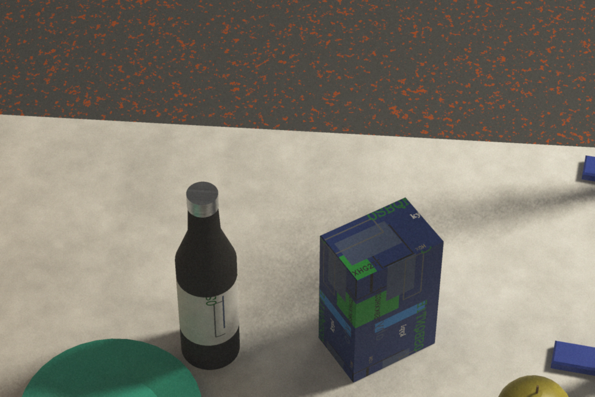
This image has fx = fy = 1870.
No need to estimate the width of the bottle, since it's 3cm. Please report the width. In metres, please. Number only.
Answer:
0.03
